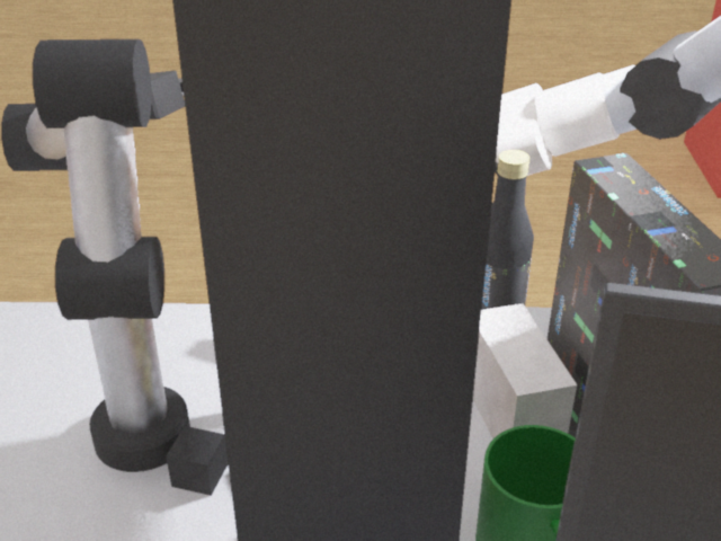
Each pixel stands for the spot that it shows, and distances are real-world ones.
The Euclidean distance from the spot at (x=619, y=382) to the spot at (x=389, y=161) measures 155 millimeters.
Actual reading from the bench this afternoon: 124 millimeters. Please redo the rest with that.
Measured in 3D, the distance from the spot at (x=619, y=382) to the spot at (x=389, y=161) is 124 millimeters.
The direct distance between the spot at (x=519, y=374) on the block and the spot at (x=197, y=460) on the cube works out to 246 millimeters.
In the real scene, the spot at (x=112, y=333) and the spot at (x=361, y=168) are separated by 331 millimeters, point to point.
